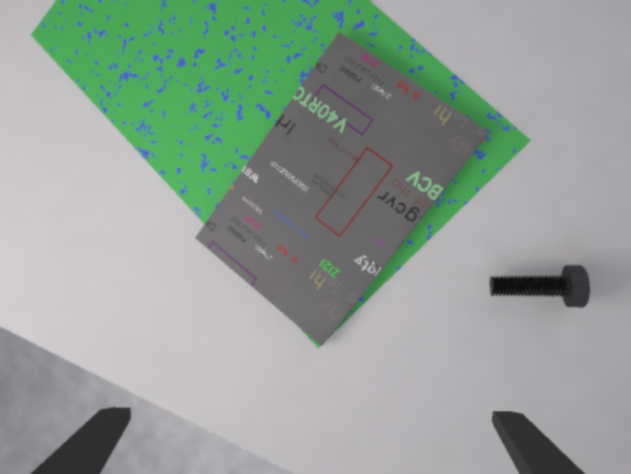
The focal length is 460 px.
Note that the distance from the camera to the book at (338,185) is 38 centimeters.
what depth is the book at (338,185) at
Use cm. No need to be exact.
38 centimeters
